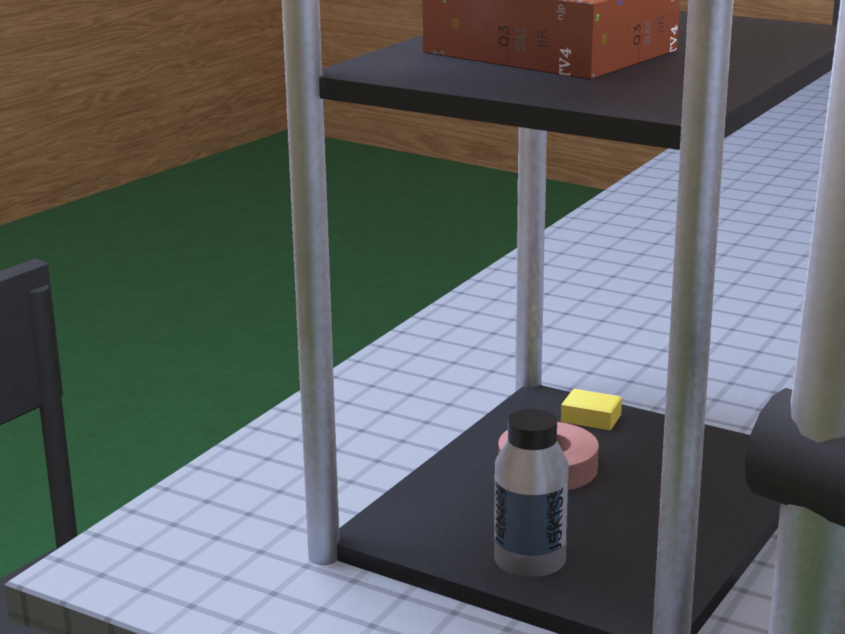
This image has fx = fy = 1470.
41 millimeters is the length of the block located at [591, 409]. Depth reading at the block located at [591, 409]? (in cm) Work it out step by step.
Actual size = 4.1 cm (from the question)
Edge pixels: (561, 404), (620, 414)
Apparent size = sqrt((620 - 561)^2 + (414 - 404)^2) = 60 px
Depth = focal length * actual size / apparent size = 1470 * 4.1 / 60 = 100.4 cm
